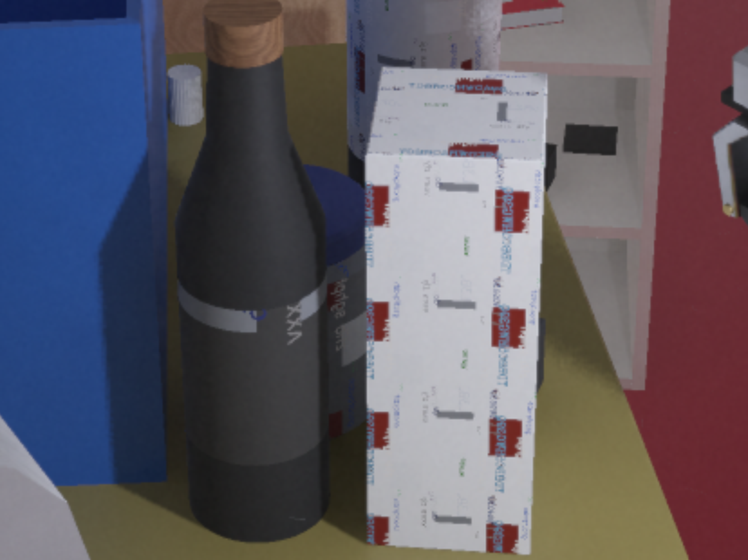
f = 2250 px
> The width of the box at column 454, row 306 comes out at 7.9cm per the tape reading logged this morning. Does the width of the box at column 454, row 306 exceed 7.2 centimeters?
Yes.
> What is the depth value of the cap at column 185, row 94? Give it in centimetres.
150.4 centimeters.
